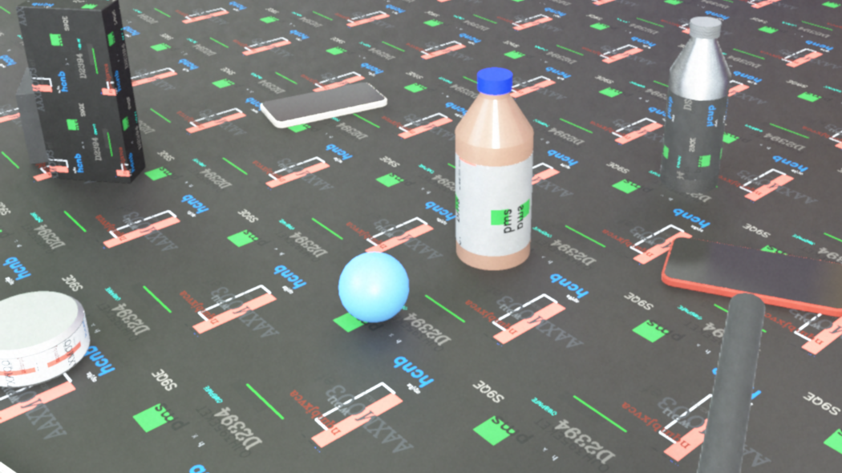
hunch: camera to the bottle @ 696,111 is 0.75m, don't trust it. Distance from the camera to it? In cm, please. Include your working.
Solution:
True size ≈ 5.8 cm
Endpoints: (667, 101), (726, 108)
Apparent size = √((726 - 667)² + (108 - 101)²) = 59 px
Focal length ≈ 1000 px
Depth = focal length · true size / apparent size = 1000 · 5.8 / 59 = 98.3 cm
